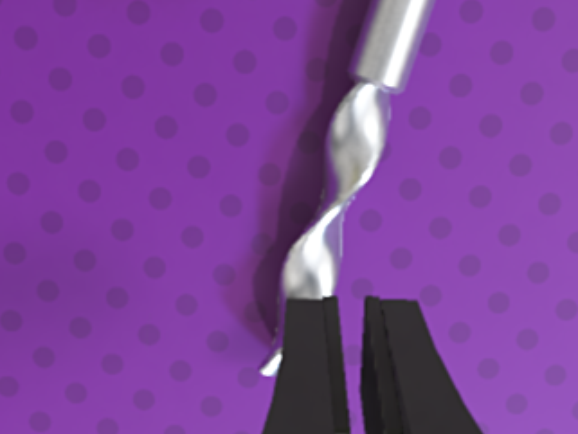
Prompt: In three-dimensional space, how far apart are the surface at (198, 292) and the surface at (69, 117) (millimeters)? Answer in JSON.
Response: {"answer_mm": 42}

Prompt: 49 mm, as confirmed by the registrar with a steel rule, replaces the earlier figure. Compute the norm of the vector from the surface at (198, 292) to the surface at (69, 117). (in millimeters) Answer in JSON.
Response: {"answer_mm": 49}

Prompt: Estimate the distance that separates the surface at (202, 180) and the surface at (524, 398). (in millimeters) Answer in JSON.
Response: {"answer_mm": 92}

